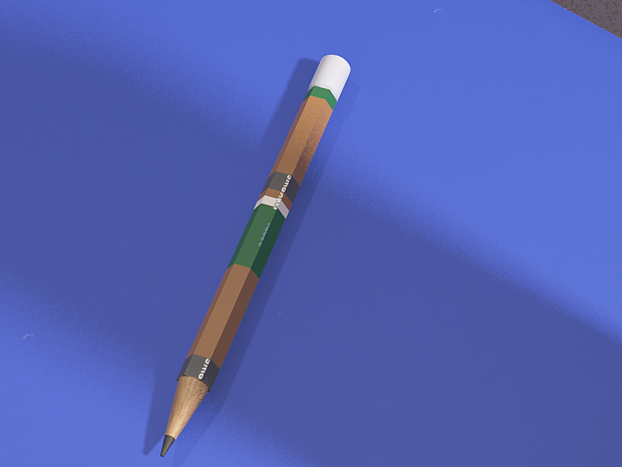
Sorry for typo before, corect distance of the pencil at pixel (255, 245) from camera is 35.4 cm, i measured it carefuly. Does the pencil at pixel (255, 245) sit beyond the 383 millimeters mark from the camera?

nope

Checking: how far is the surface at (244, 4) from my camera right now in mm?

414

